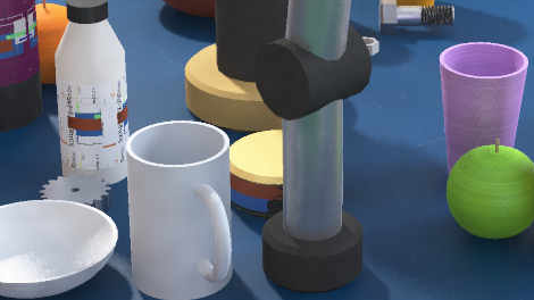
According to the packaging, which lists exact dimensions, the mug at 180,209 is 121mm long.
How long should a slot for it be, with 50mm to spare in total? 171mm
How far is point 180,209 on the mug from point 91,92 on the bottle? approx. 179mm
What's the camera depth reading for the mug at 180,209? approx. 1056mm
